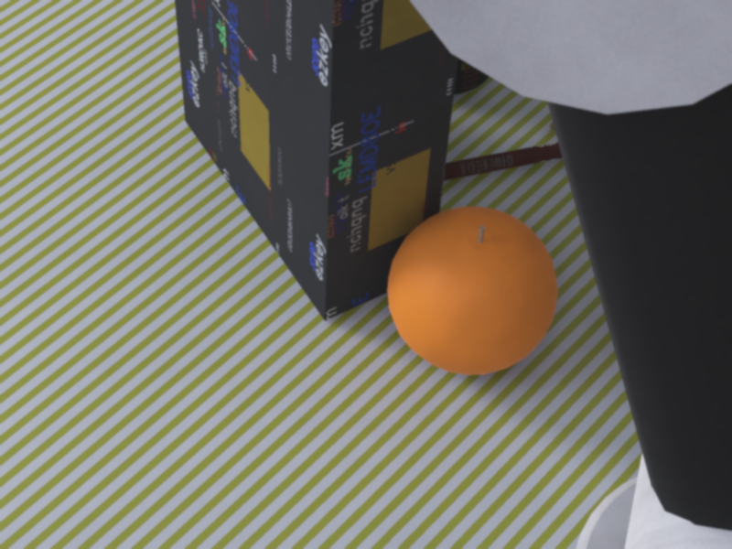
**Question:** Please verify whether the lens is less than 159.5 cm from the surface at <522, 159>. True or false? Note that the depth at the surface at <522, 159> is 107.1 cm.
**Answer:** True.

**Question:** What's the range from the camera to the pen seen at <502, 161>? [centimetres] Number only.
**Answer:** 106.8

